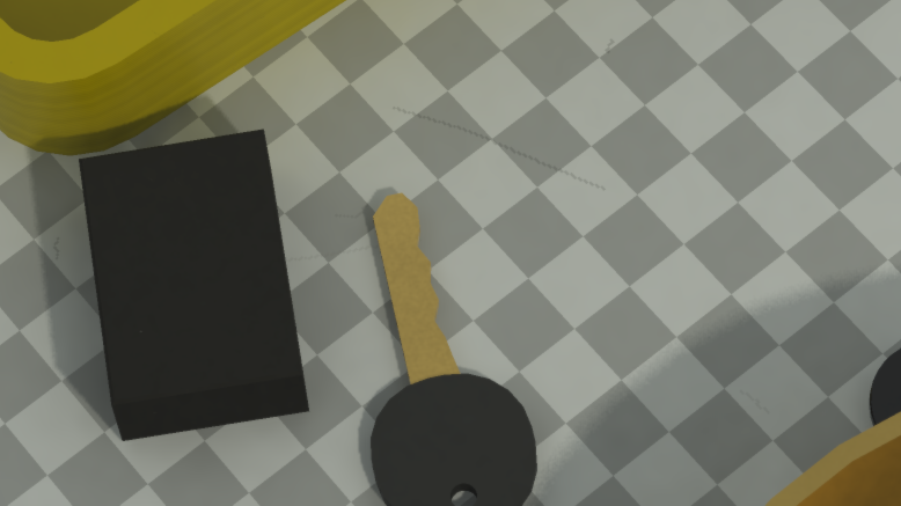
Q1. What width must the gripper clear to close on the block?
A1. Roughly 2.9 cm.

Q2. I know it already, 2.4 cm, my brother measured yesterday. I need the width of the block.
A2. I'll go with the given 2.4 cm.

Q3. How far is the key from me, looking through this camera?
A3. 49.4 cm from the camera.

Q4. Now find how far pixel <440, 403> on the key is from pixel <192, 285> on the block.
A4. Straight line: 3.5 cm.

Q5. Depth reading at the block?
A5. The camera is 49.3 cm from the block.

